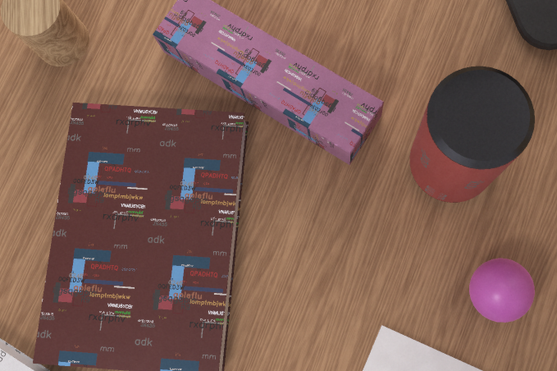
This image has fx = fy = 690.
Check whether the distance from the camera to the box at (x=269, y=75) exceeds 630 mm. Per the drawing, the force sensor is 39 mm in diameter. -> no
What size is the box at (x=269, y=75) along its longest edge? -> 182 mm
